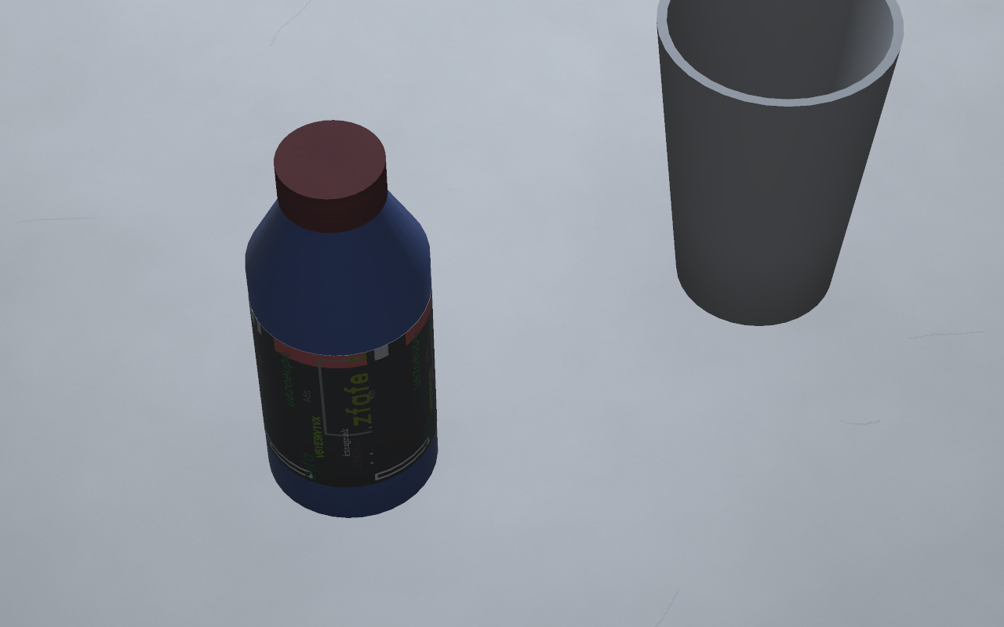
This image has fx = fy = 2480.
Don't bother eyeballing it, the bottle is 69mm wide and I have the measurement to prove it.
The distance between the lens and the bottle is 918mm.
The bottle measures 69mm across.
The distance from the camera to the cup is 979mm.
